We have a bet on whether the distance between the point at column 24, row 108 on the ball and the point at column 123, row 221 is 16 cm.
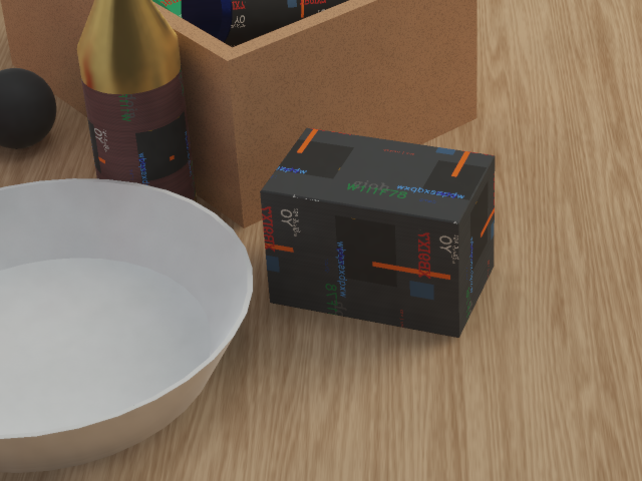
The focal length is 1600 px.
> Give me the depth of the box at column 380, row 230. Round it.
Looks like 89 cm.
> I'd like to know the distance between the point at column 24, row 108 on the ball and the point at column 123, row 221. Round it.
Just about 14 cm.
